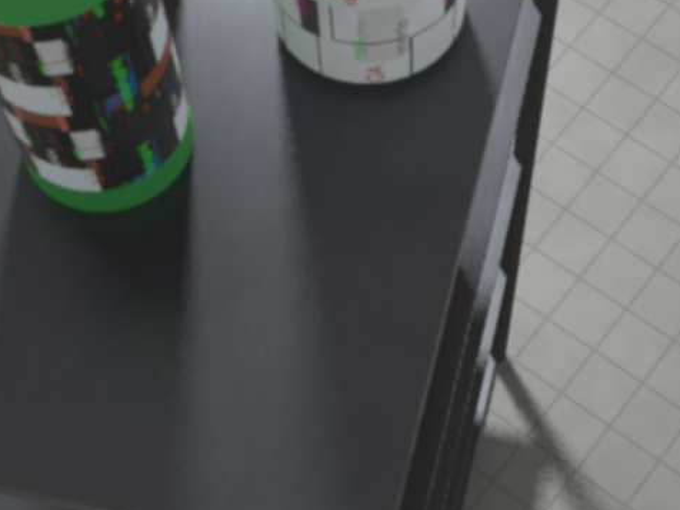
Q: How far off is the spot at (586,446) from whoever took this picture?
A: 1.126 meters
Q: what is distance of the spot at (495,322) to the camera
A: 0.999 meters
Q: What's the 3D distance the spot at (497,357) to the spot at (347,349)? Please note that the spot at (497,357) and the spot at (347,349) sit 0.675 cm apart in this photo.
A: About 0.675 meters, going by the photo. Is 0.675 cm a typo?
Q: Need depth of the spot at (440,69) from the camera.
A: 0.542 meters
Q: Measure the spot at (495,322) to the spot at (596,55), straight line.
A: 0.397 meters
